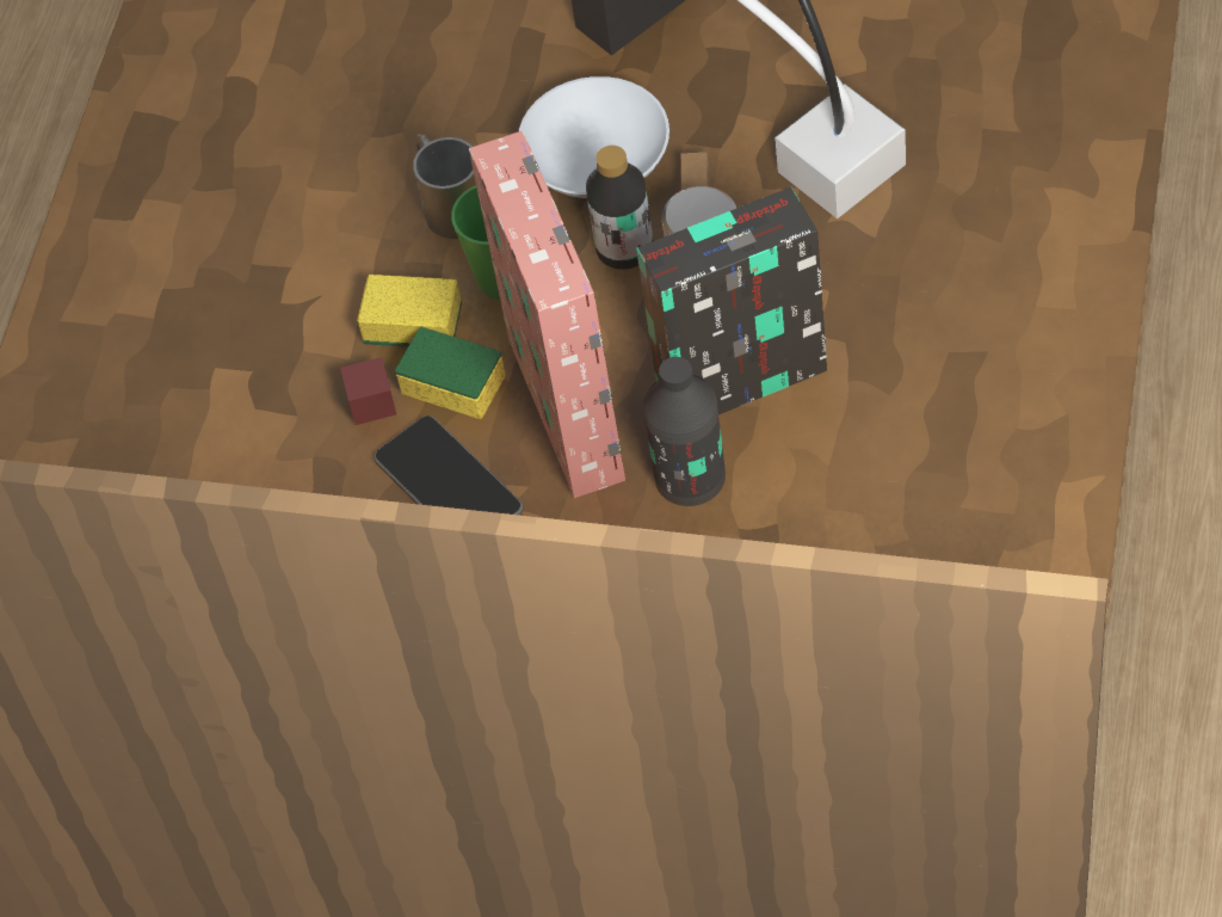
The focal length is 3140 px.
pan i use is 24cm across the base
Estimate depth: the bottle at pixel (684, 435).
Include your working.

Physical span ≈ 6.8 cm
Edge pixels: (648, 436), (720, 426)
Apparent span = sqrt((720 - 648)^2 + (436 - 426)^2) = 73 px
Distance from the camera = focal length * physical span / apparent span = 3140 * 6.8 / 73 = 292.5 cm
